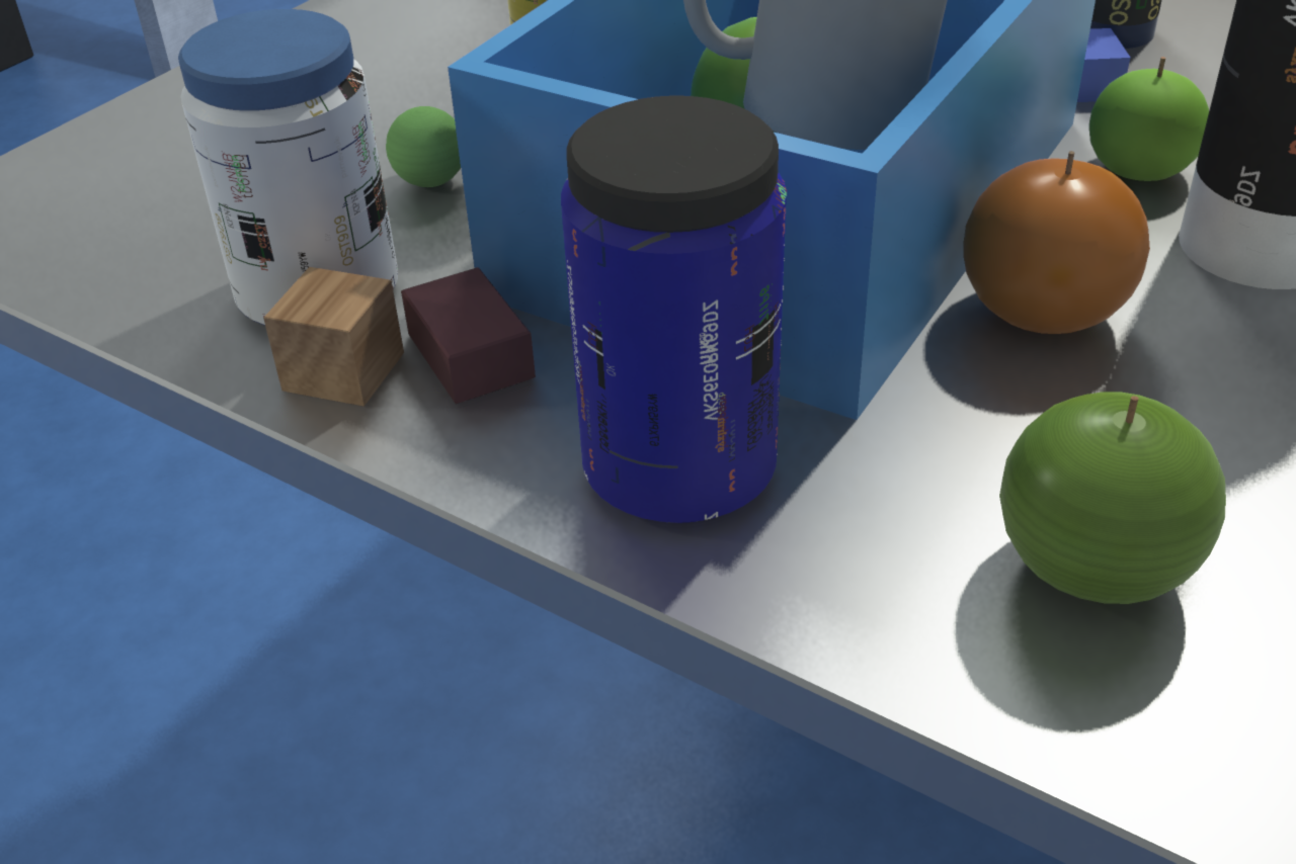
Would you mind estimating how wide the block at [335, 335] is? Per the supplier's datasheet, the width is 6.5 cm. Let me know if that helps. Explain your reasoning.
Physical span = 6.5 cm (given)
No estimate is needed, so the answer is 6.5 cm.
